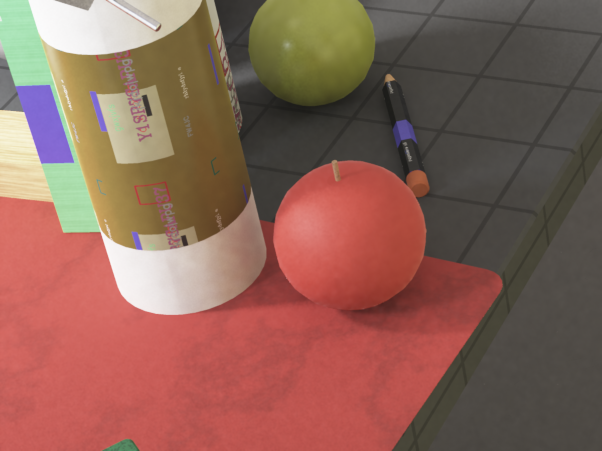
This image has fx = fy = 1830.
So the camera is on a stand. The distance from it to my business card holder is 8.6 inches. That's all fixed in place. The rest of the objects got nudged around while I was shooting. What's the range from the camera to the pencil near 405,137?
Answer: 37.3 inches
